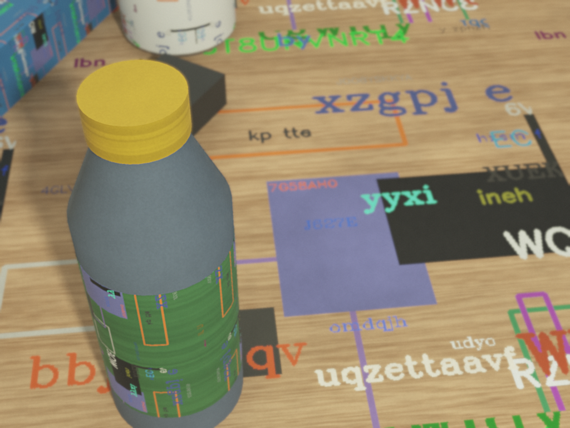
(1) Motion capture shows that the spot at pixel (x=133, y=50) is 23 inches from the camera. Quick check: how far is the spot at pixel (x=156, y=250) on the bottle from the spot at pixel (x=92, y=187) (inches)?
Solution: Around 1.2 inches.
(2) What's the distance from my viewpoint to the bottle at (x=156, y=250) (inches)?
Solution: Around 11.3 inches.
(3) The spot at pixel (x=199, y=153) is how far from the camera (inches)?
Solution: Around 11.6 inches.
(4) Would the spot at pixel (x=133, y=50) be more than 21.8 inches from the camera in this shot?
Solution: Yep.
